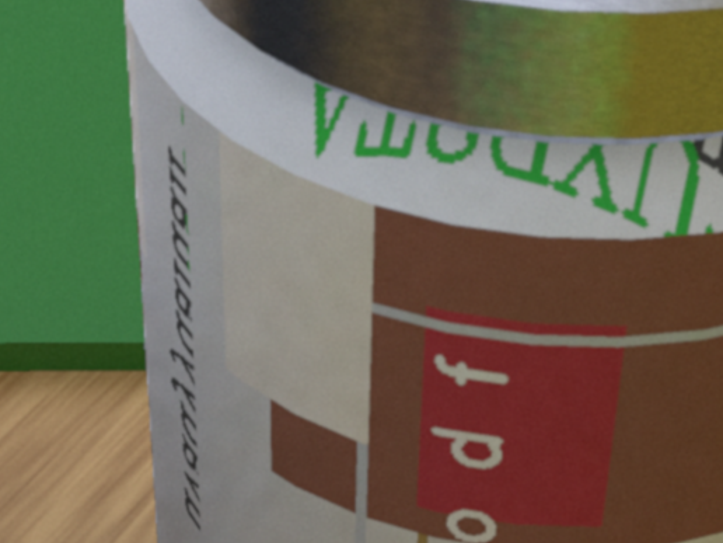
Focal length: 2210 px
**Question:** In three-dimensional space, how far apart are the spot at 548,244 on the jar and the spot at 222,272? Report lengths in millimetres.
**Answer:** ~32 mm

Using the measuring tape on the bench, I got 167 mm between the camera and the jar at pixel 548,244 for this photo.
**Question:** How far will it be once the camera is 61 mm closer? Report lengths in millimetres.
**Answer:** 106 mm

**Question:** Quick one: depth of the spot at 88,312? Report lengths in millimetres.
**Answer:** ~292 mm

